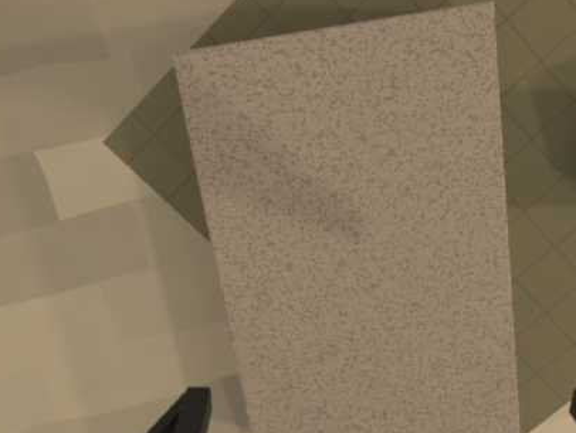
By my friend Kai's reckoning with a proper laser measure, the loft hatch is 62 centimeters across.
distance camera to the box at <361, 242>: 19.2 centimeters
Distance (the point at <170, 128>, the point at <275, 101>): 5.8 centimeters
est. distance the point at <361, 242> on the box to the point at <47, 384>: 15.7 centimeters
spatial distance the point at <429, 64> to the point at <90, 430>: 21.3 centimeters
